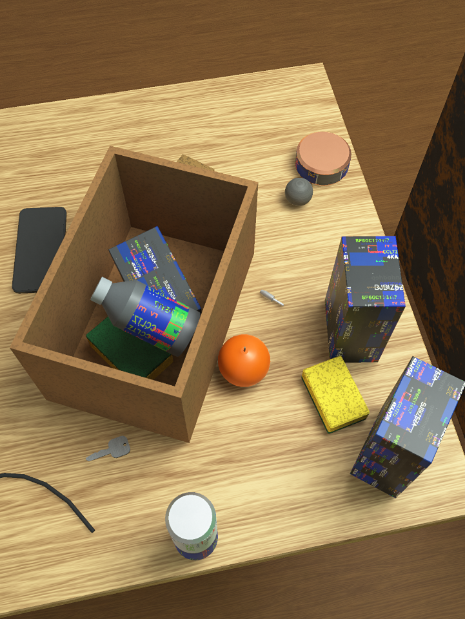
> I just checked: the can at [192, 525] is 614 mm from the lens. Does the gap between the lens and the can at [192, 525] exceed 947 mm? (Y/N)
N
